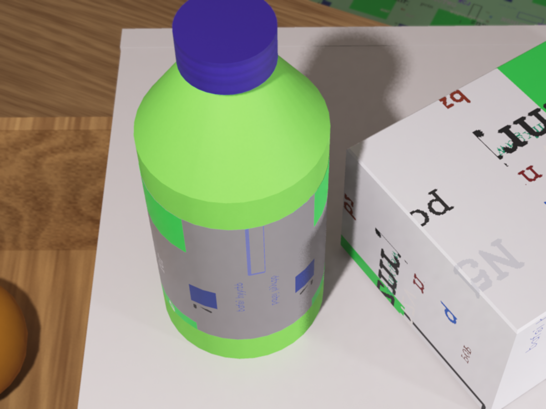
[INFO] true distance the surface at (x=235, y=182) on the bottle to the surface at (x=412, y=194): 7.7 centimetres
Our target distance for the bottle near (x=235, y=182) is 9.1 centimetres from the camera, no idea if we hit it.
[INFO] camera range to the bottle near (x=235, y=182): 32 centimetres
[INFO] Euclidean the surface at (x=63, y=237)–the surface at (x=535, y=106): 30 centimetres
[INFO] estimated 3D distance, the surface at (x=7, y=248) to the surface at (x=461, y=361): 31.2 centimetres
